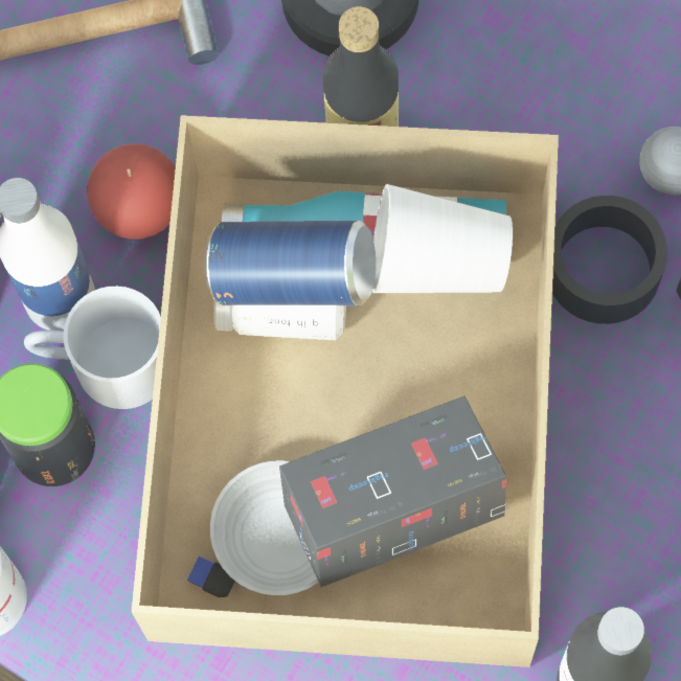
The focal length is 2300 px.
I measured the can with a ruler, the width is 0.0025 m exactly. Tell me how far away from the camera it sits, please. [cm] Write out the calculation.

0.0025 m can't be right, so I'll go by the picture.
Physical size ≈ 6.5 cm
Edge pixels: (289, 221), (289, 304)
Size in the image = 304 - 221 = 83 px
Distance from the camera = focal length * physical size / size in the image = 2300 * 6.5 / 83 = 180.1 cm
